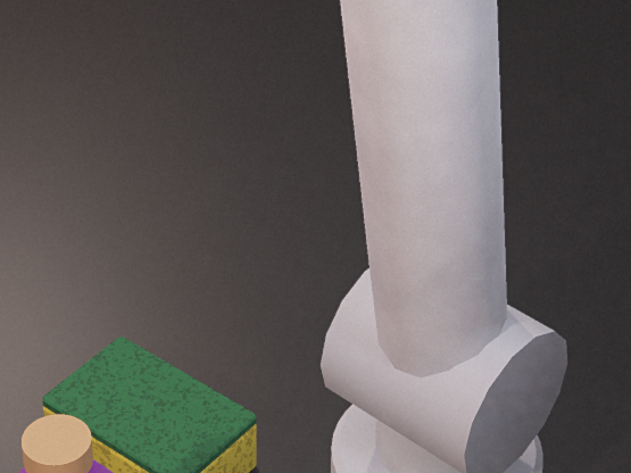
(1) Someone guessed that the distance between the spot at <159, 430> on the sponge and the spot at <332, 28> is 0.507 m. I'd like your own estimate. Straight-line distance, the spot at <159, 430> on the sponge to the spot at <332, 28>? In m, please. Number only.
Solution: 0.446
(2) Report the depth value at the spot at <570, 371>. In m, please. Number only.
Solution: 1.082
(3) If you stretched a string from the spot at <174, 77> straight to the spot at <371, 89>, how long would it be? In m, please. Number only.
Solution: 0.531
